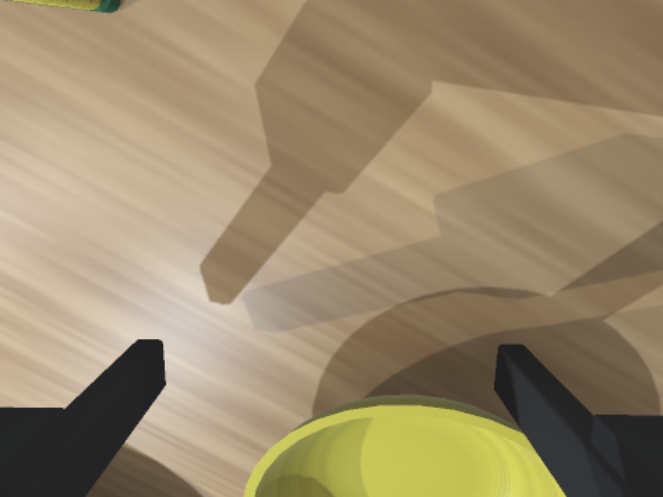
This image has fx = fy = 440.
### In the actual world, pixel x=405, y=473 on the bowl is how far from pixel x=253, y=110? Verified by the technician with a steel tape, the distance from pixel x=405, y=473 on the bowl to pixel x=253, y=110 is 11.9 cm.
11.9 cm

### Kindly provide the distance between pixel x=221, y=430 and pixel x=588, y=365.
11.7 cm

